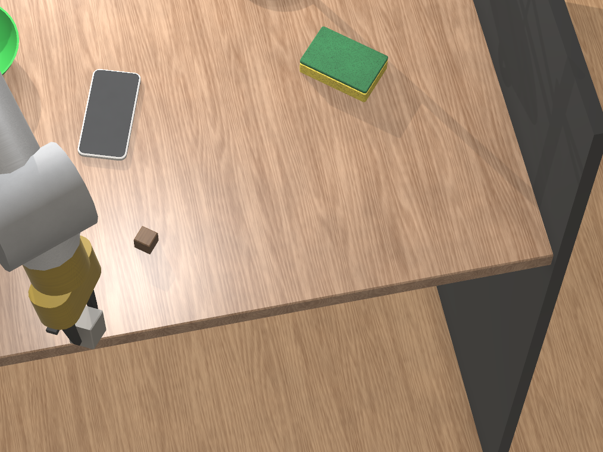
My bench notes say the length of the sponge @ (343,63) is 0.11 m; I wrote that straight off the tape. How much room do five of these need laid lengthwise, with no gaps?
0.55 m

